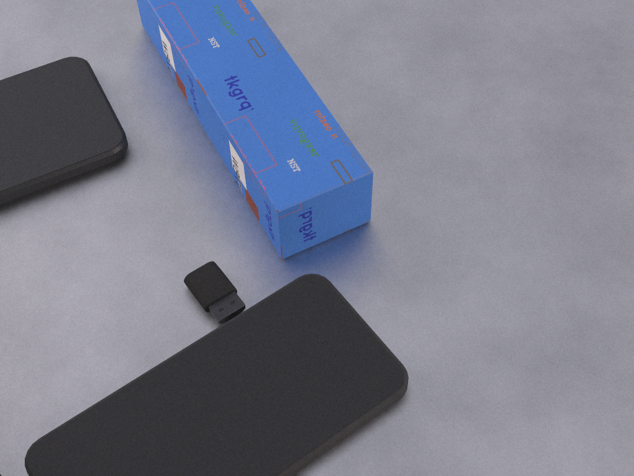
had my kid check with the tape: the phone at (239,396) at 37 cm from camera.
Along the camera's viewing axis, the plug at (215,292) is 39.9 cm out.
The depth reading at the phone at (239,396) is 37 cm.
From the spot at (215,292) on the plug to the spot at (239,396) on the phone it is 5.2 cm.
